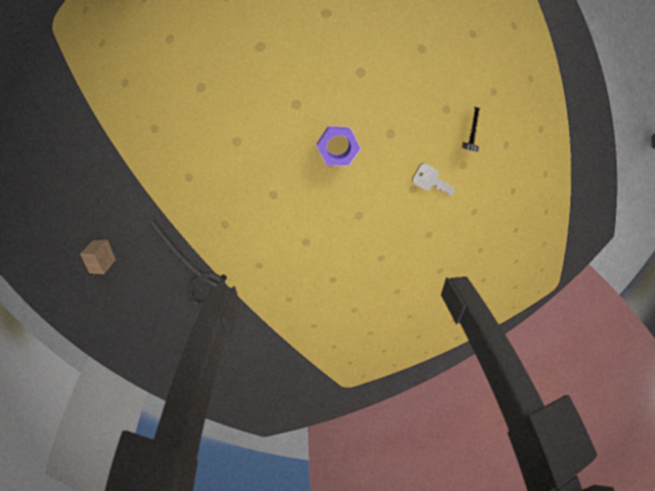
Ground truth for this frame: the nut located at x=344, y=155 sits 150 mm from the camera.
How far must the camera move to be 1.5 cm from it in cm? 13.5 cm
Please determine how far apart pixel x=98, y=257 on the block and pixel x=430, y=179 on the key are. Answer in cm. 27.5 cm
